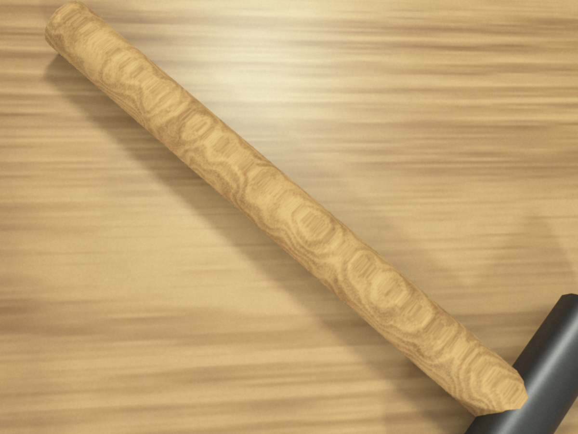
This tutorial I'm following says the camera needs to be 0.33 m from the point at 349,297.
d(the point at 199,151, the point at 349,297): 0.087 m.
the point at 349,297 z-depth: 0.269 m.
